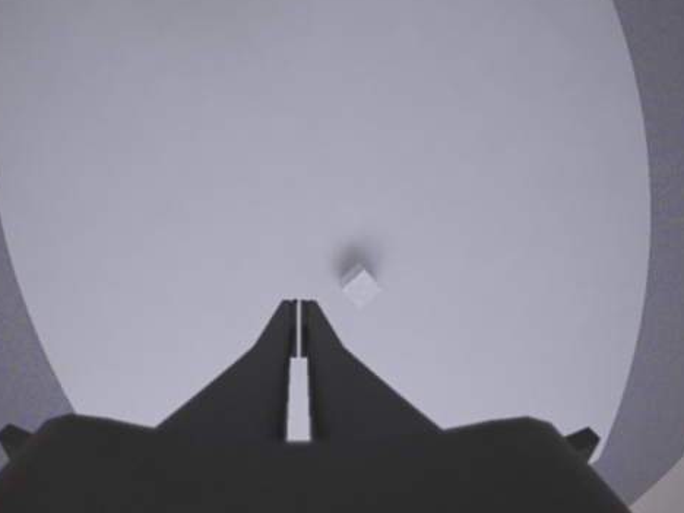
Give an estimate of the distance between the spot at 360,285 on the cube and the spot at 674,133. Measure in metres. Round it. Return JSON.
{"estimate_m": 2.16}
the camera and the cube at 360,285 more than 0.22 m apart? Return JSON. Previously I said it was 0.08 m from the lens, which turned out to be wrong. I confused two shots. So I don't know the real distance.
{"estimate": true}
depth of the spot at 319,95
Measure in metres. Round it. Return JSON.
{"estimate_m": 0.32}
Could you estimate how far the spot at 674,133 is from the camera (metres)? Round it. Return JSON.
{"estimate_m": 1.17}
